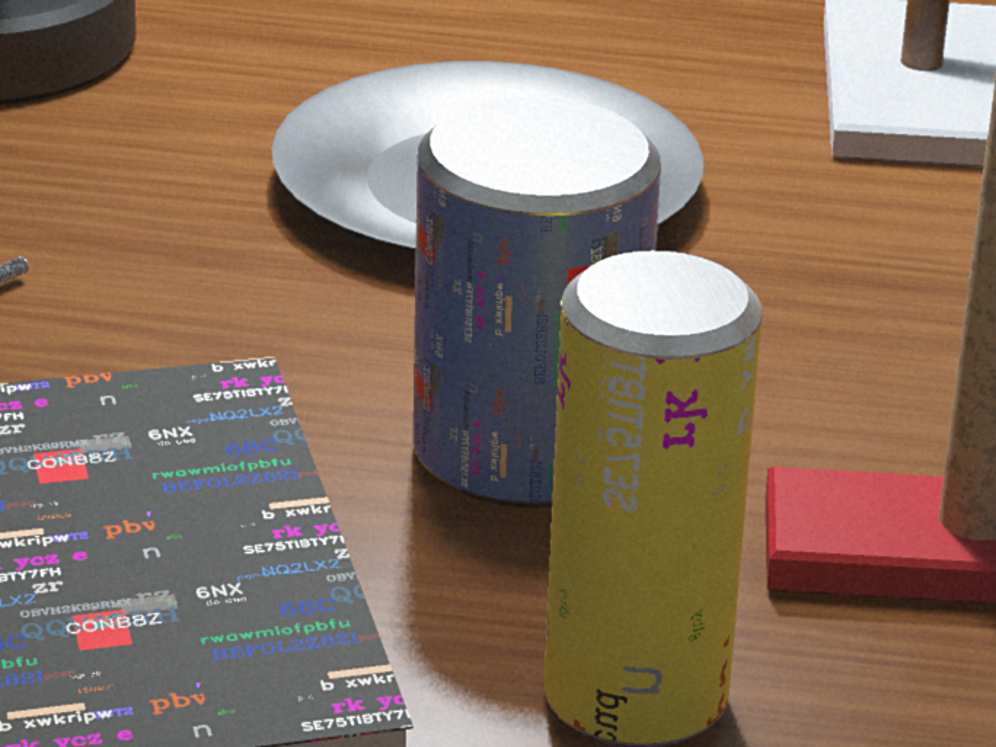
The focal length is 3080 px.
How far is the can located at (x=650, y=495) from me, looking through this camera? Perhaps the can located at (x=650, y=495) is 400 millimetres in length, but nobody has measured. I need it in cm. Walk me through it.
True size ≈ 13.9 cm
Endpoints: (624, 745), (667, 252)
Apparent size = √((667 - 624)² + (745 - 252)²) = 495 px
Depth = focal length · true size / apparent size = 3080 · 13.9 / 495 = 86.5 cm
